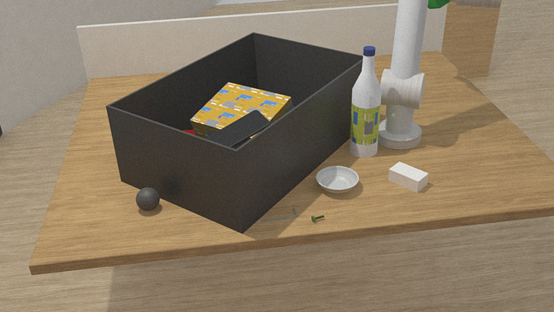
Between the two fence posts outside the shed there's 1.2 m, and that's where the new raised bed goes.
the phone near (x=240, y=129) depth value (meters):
1.37
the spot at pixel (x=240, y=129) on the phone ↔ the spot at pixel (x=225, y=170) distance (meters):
0.15
